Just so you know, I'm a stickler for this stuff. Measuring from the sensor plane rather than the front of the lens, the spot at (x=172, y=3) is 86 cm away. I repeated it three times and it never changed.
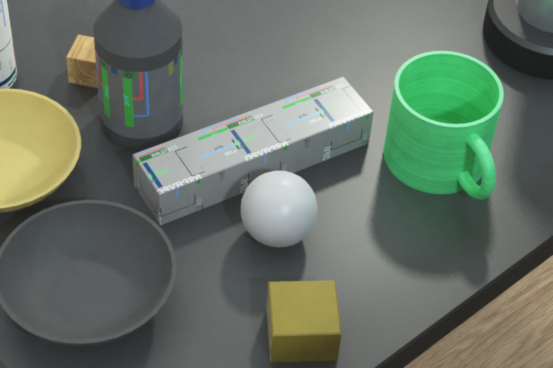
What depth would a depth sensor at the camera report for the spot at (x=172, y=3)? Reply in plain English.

You said it's 86 cm.

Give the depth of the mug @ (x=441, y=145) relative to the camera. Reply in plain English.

The camera is 72.5 cm from the mug @ (x=441, y=145).

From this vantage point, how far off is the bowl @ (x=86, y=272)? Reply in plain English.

70.2 cm.

